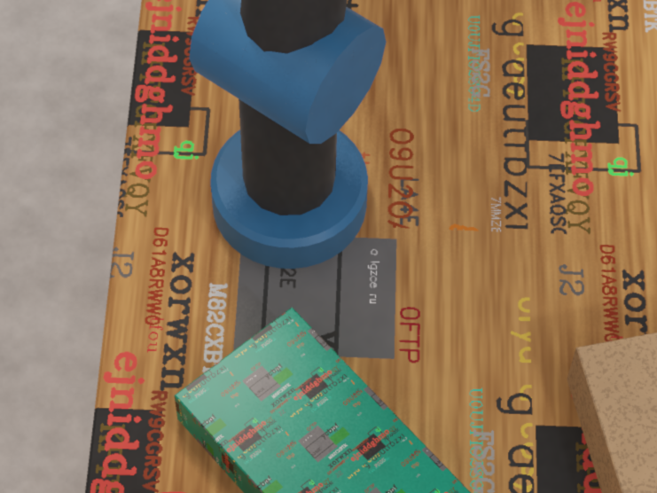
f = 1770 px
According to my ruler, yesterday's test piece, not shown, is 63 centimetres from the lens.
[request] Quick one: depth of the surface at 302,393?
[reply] Approx. 106.5 centimetres.
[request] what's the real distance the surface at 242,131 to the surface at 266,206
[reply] Approx. 6.2 centimetres.
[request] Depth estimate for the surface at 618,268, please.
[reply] Approx. 115.3 centimetres.
